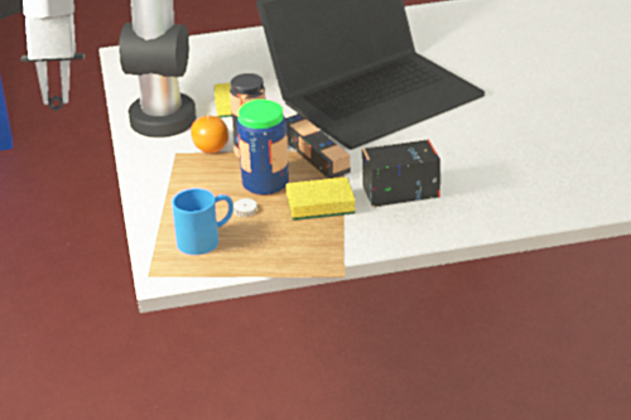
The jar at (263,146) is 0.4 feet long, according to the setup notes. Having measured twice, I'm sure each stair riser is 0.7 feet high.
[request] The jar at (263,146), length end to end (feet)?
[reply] 0.4
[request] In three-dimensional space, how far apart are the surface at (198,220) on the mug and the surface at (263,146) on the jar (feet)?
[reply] 0.5
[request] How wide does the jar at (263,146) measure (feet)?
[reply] 0.2
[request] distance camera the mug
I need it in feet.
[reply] 4.5
